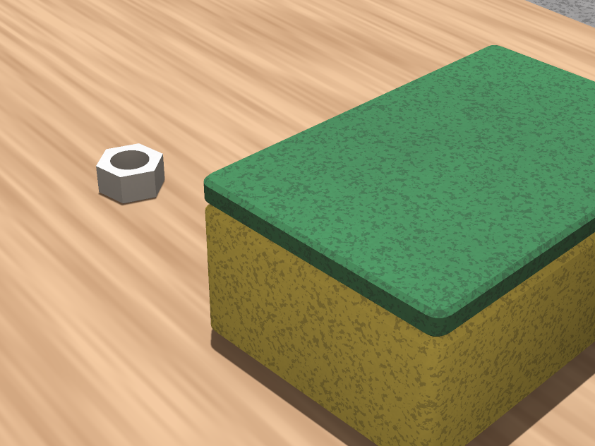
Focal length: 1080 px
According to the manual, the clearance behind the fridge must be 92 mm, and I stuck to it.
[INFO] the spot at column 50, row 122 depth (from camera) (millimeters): 329
